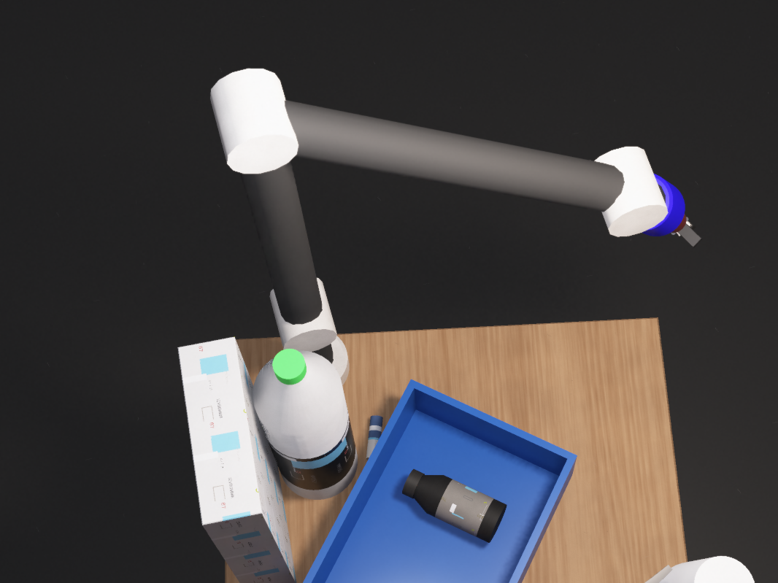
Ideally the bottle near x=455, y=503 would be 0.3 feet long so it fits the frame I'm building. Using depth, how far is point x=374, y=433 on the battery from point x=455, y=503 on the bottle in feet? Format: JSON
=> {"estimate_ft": 0.4}
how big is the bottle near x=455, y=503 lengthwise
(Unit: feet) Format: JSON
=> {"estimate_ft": 0.4}
